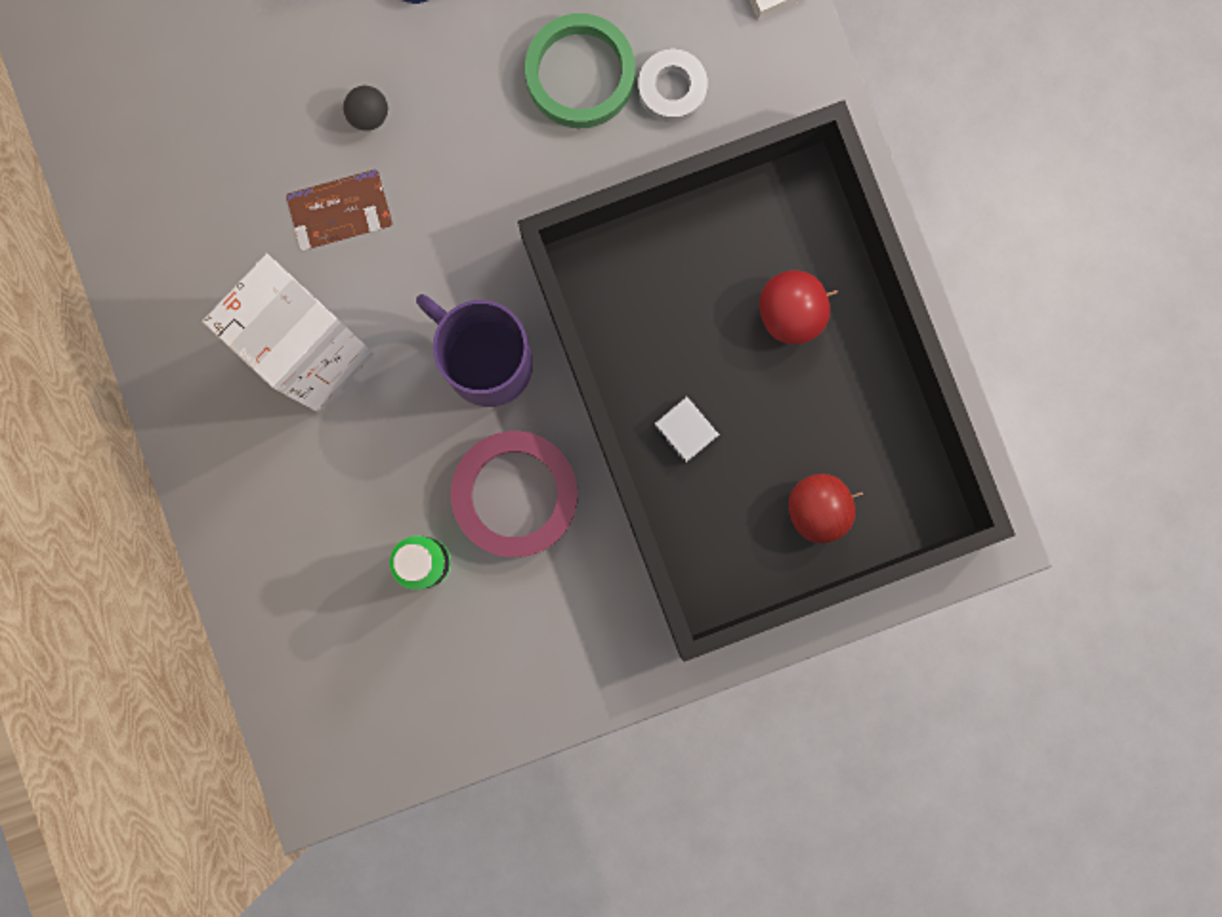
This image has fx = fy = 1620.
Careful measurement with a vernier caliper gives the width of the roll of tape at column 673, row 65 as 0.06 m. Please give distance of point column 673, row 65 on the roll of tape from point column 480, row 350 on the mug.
roughly 0.3 m

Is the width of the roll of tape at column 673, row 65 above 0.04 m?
yes

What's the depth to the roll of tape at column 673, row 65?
roughly 1.41 m

